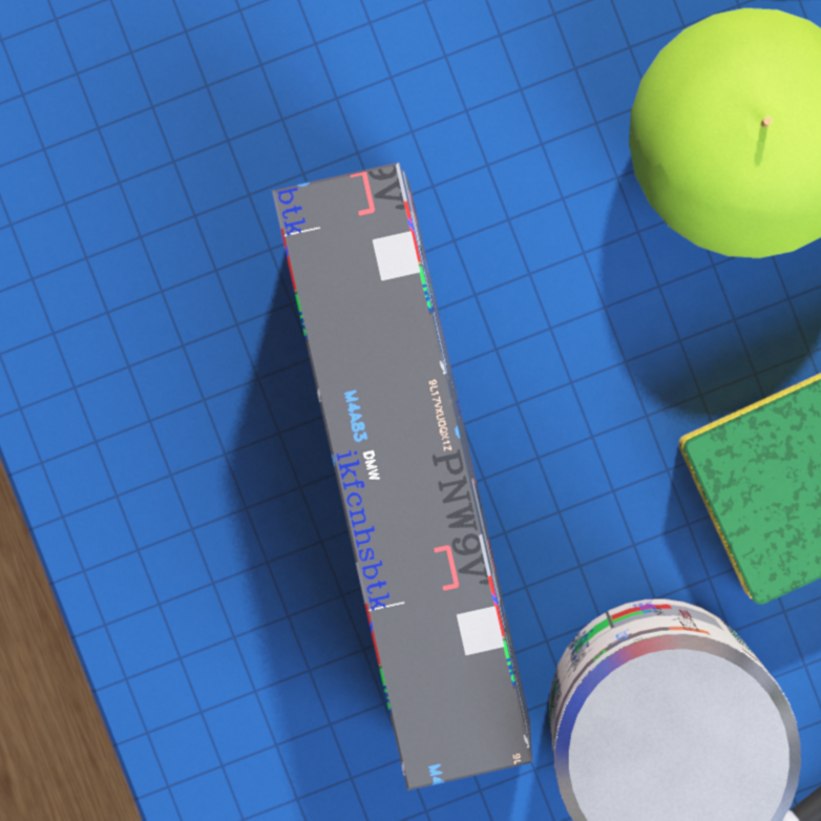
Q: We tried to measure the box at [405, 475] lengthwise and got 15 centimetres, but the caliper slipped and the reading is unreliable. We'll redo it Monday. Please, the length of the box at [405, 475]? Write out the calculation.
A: Distance: about 75.4 cm
Opposite edges: (338, 176), (473, 774)
Size in the image = sqrt((473 - 338)^2 + (774 - 176)^2) = 613 px
Focal length: about 2460 px
Actual size = distance * size in the image / focal length = 75.4 * 613 / 2460 = 18.8 cm
